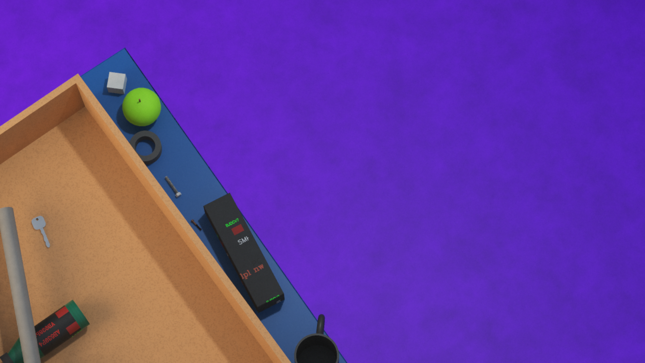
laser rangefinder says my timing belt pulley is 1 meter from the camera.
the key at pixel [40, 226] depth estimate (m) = 3.2
